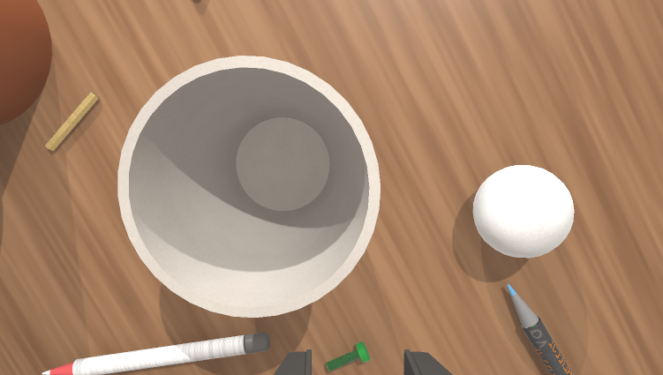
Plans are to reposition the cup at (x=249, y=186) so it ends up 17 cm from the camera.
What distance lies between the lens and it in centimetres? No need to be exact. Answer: 22
